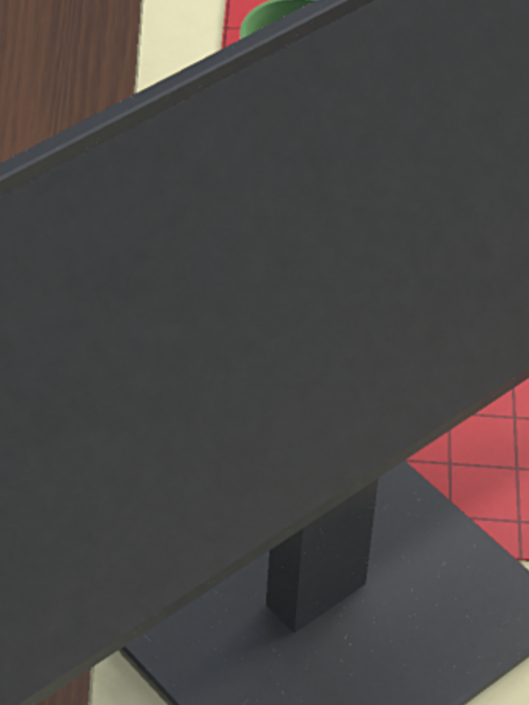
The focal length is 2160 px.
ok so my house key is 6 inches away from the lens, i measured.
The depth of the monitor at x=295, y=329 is 40.1 inches.
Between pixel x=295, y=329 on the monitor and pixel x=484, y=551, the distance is 12.5 inches.
